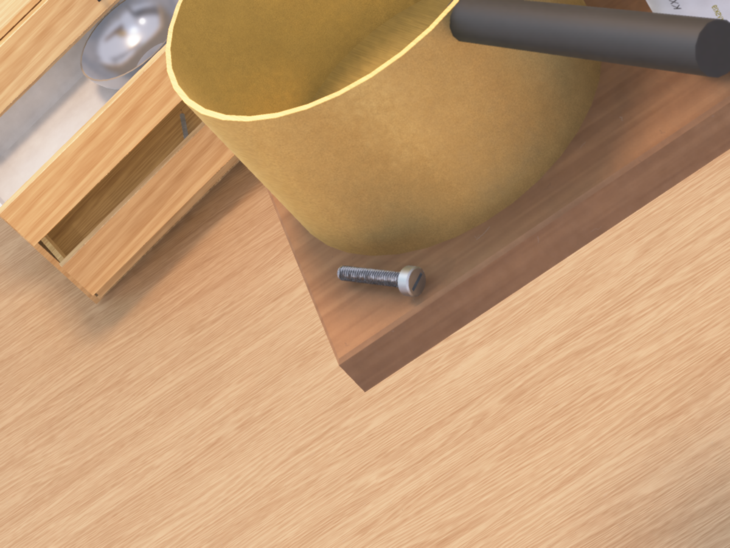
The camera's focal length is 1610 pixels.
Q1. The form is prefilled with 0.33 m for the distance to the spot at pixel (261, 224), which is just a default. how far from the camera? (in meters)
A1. 2.481 m

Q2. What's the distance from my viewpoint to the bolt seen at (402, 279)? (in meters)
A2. 0.796 m

